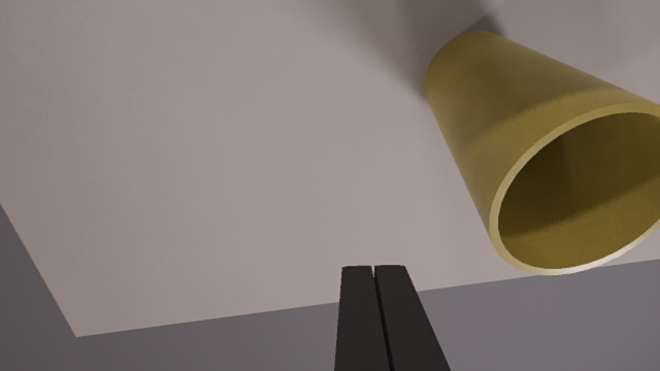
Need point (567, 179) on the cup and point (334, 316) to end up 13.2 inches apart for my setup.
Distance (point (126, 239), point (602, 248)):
9.1 inches
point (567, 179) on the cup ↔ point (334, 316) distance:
50.9 inches
